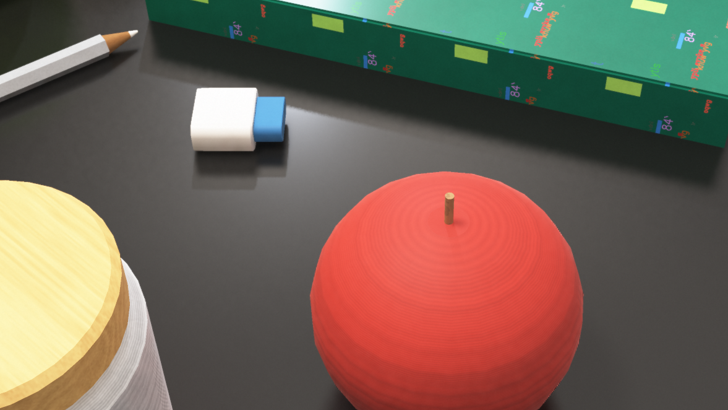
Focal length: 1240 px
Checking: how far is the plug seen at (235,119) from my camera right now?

Roughly 45.7 cm.

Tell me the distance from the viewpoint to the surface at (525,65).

The camera is 46.4 cm from the surface at (525,65).

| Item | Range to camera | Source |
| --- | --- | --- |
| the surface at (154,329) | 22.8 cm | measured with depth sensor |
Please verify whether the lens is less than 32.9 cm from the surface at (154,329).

yep

